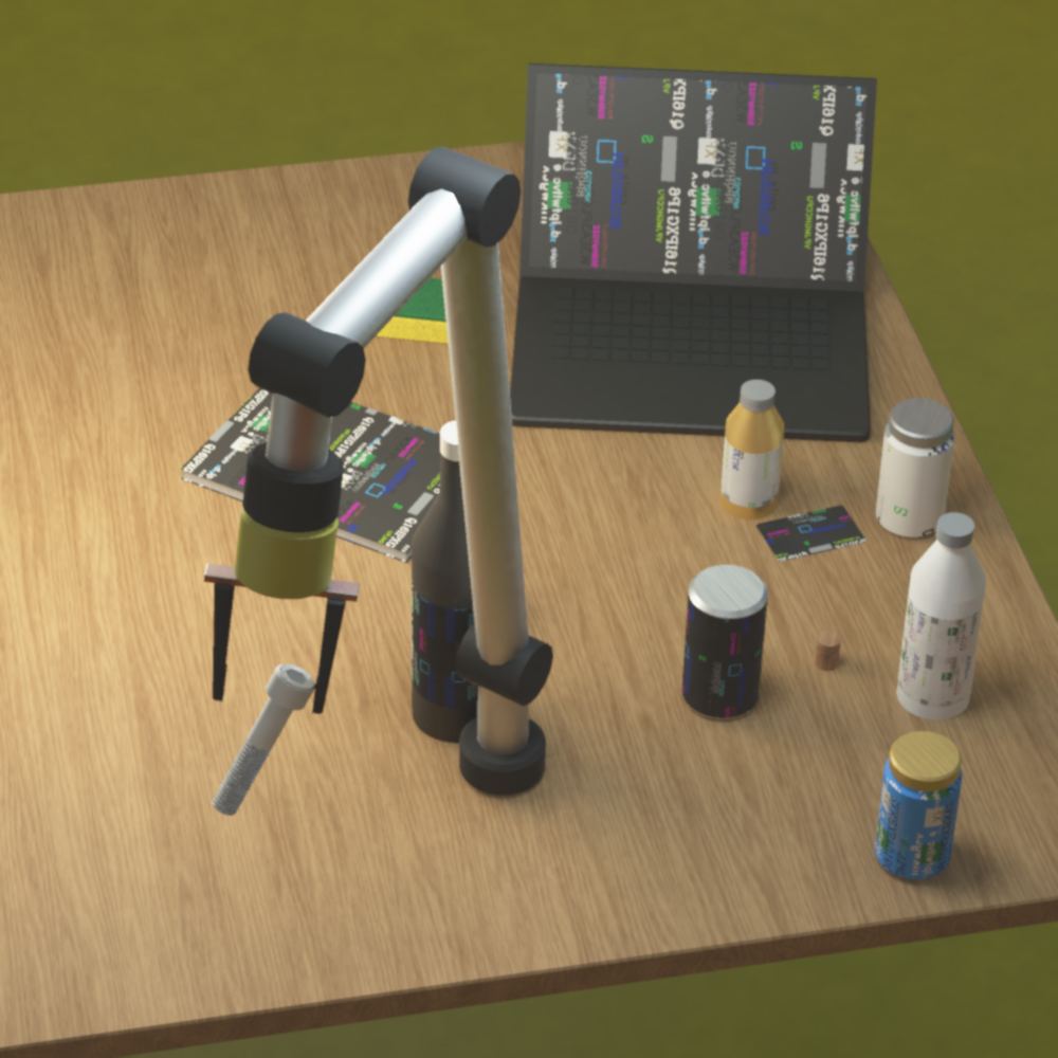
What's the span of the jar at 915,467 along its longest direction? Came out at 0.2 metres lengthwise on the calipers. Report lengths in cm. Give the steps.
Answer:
True size = 20.0 cm (your figure)
No estimate is needed, so the answer is 20.0 cm.
